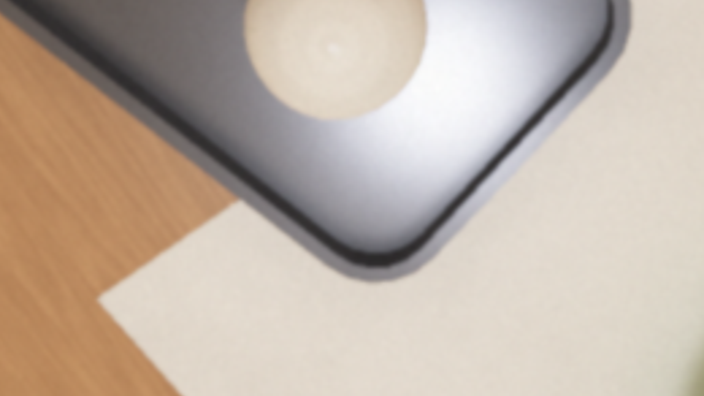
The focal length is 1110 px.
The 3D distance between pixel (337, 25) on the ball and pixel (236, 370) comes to 16.1 cm.
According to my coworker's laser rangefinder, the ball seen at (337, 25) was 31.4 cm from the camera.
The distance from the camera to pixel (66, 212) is 40.2 cm.
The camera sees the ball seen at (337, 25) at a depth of 31.4 cm.
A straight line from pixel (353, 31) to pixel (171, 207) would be 11.8 cm long.
